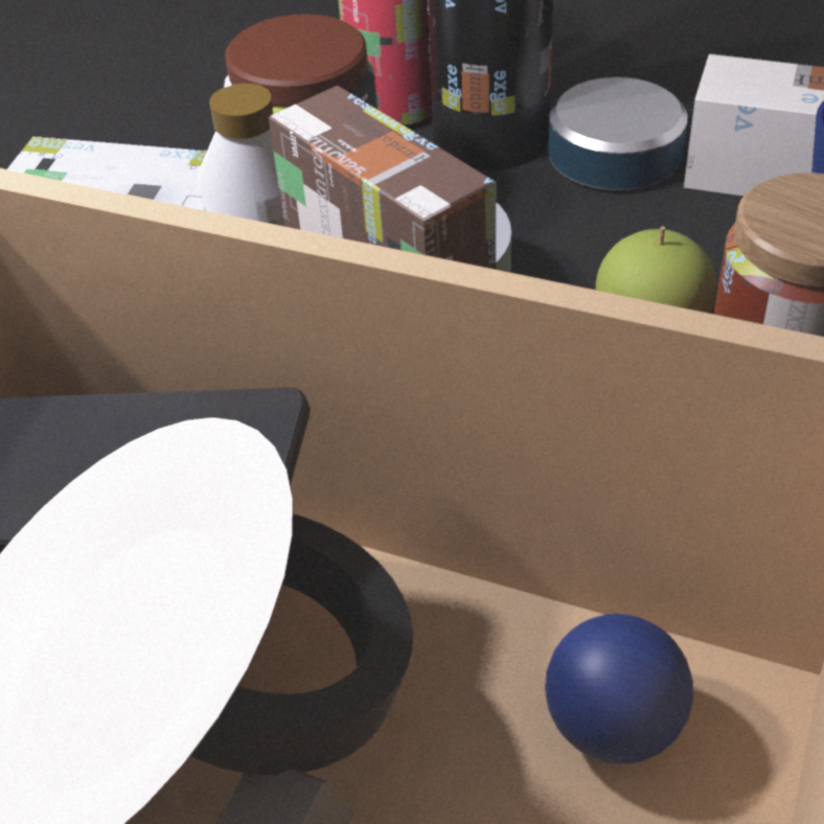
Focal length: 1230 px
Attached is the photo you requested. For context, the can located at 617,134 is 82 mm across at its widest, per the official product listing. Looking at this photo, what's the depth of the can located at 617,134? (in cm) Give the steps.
Physical size ≈ 8.2 cm, as given
Edge pixels: (549, 134), (685, 134)
Size in the image = 685 − 549 = 136 px
Distance from the camera = focal length × physical size ÷ size in the image = 1230 × 8.2 ÷ 136 = 74.2 cm
